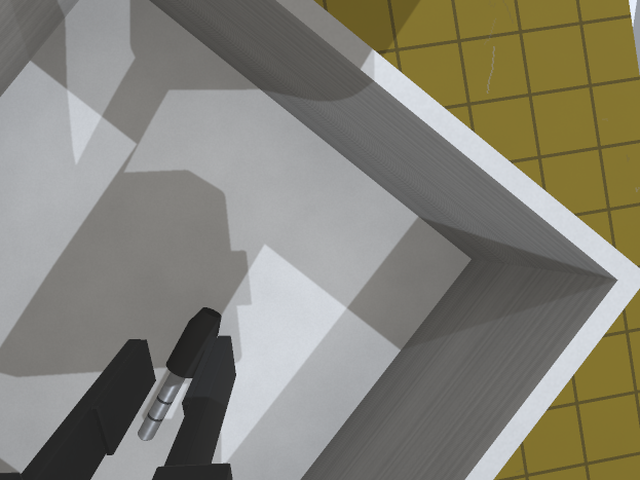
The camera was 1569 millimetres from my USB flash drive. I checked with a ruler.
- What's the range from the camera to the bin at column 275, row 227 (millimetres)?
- 147 millimetres
